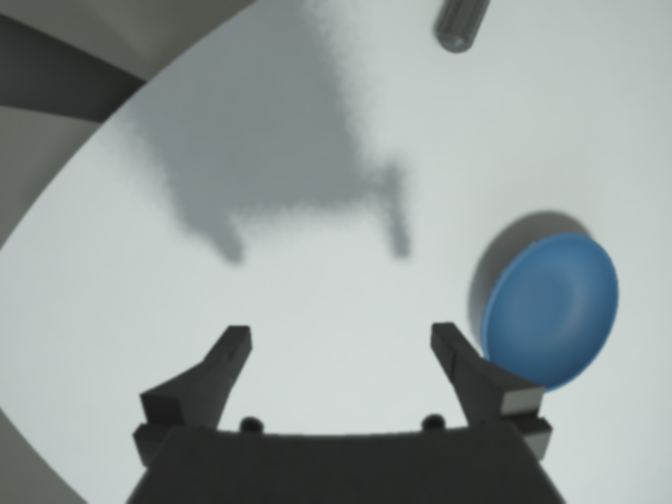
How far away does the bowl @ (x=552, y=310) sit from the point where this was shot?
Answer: 194 millimetres
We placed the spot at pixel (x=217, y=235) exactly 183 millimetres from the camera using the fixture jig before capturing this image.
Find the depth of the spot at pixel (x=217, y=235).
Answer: 183 millimetres
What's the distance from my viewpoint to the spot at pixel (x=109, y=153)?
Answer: 172 millimetres
